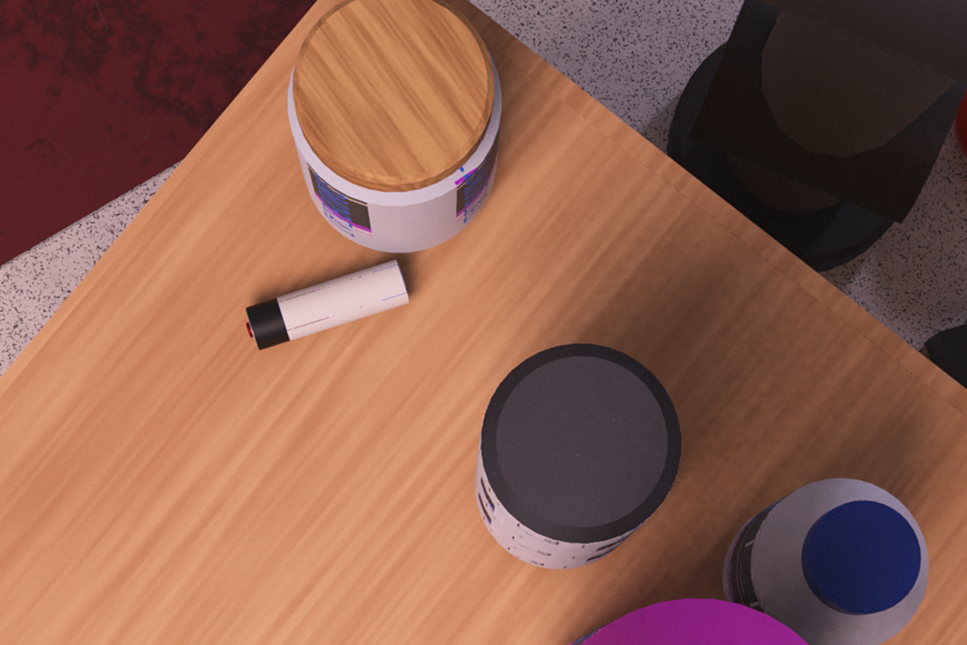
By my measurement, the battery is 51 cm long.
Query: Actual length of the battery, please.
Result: Roughly 51 millimeters. The 51 cm figure must have the wrong number or unit.
